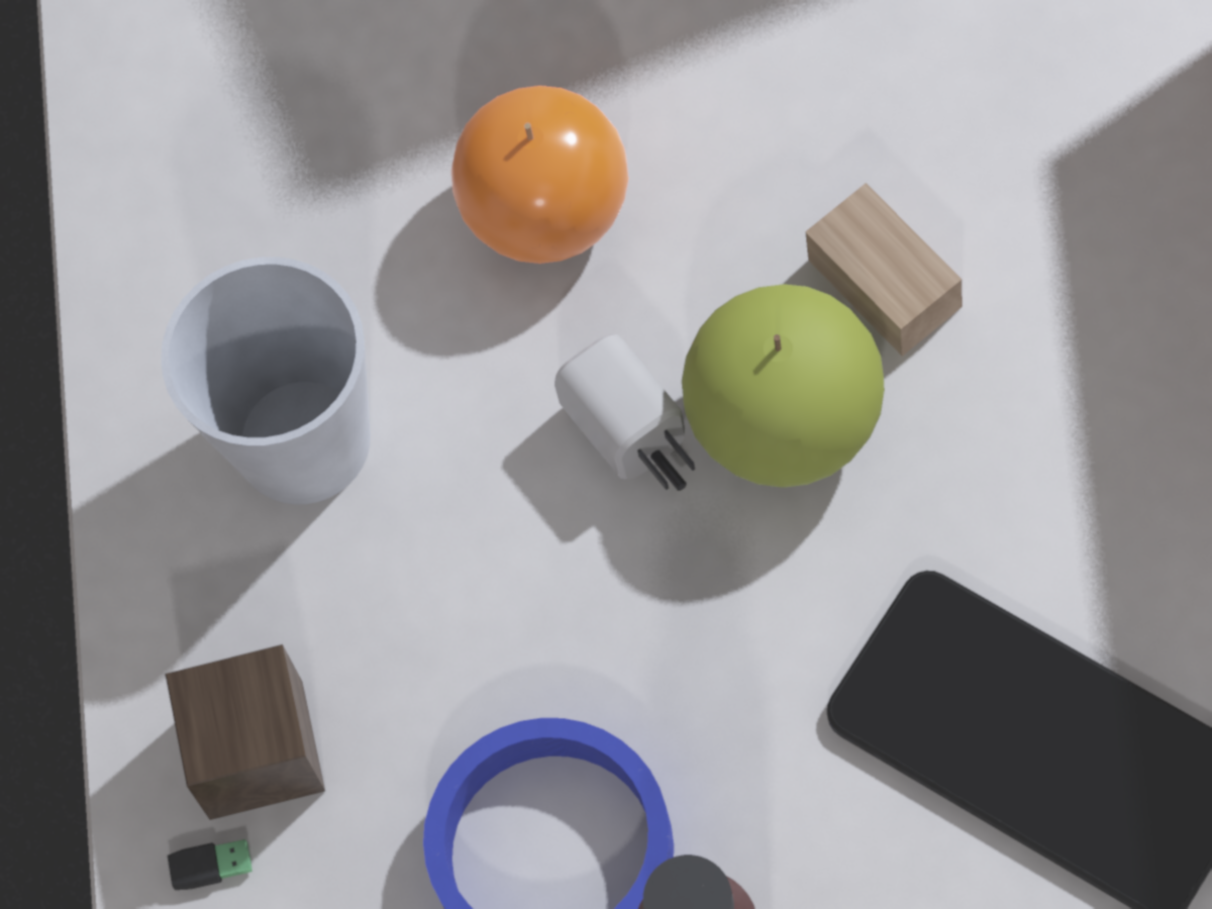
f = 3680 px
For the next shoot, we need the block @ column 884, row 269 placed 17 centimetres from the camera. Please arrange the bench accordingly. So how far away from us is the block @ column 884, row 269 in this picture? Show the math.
Physical span ≈ 6.1 cm
Opposite edges: (829, 212), (938, 324)
Apparent span = √((938 − 829)² + (324 − 212)²) = 156 px
Depth = focal length × physical span / apparent span = 3680 × 6.1 / 156 = 143.9 cm
